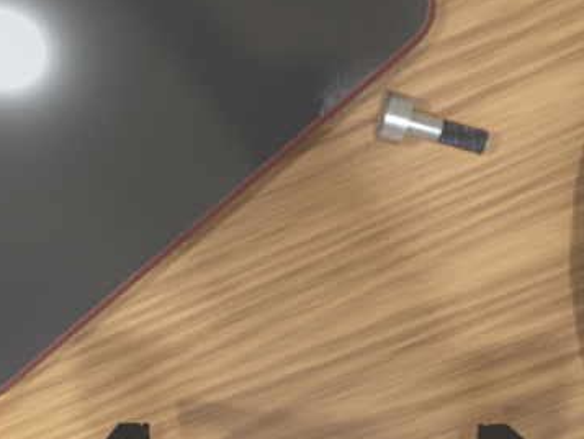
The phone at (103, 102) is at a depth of 15.3 centimeters.
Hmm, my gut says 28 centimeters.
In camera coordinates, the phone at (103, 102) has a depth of 15.3 centimeters.
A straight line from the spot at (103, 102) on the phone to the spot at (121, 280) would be 4.2 centimeters long.
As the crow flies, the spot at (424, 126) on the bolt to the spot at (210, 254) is 5.9 centimeters.
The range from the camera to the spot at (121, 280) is 16.1 centimeters.
